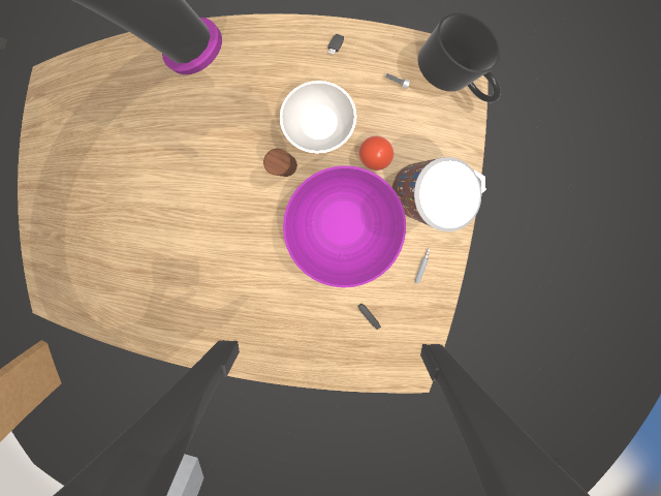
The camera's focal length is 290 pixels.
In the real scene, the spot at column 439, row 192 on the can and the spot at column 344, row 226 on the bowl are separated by 14.5 cm, point to point.
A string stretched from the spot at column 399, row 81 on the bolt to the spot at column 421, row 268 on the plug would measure 25.3 cm.
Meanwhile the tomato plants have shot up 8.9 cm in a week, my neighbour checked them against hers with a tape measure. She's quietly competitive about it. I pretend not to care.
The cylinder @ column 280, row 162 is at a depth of 29.2 cm.
